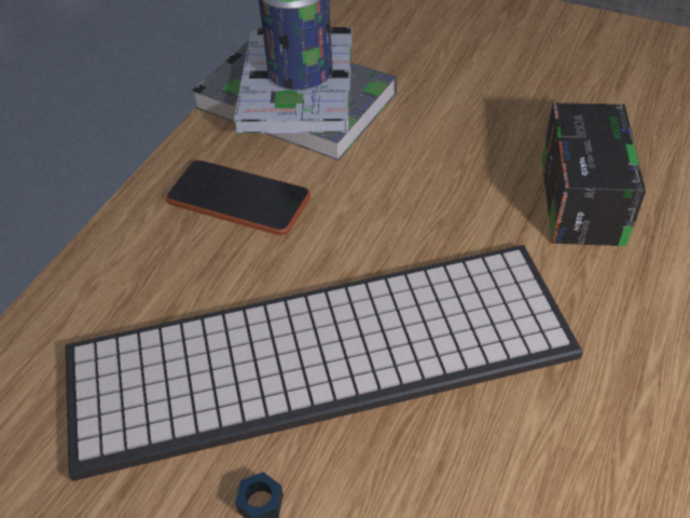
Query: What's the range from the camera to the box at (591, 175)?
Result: 74.2 cm
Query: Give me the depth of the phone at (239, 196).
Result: 83.5 cm
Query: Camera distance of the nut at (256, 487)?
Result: 62.1 cm
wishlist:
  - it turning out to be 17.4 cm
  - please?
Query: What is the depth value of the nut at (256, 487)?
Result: 62.1 cm
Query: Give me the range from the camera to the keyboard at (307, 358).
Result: 68.8 cm
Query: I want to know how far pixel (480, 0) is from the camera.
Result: 108.5 cm
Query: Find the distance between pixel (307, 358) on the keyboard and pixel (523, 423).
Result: 18.7 cm
